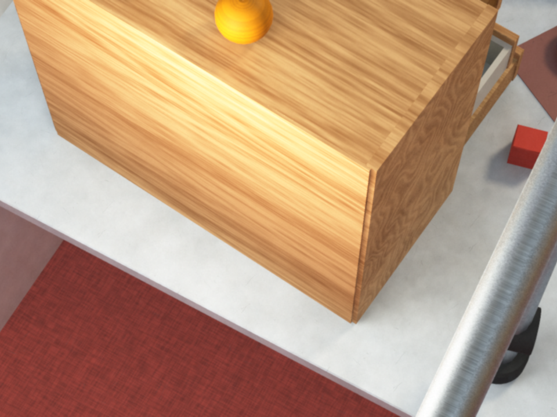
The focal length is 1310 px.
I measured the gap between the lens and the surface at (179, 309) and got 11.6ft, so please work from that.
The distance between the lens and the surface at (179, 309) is 11.6ft.
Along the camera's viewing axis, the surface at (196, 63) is 6.4ft out.
